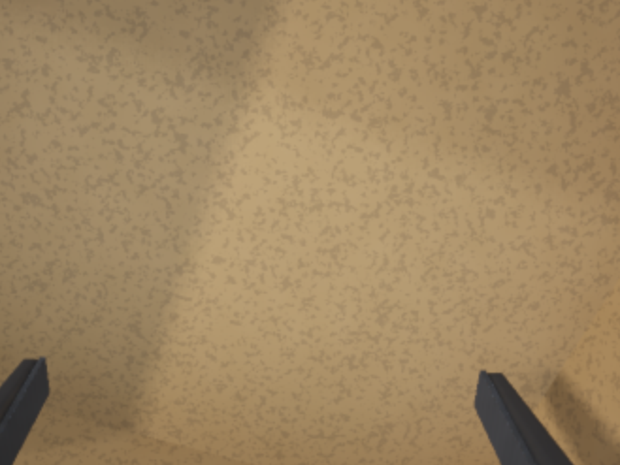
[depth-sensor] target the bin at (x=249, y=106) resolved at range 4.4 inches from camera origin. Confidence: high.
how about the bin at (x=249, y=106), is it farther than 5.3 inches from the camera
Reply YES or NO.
NO
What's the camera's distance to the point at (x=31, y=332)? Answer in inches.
5.2 inches from the camera.
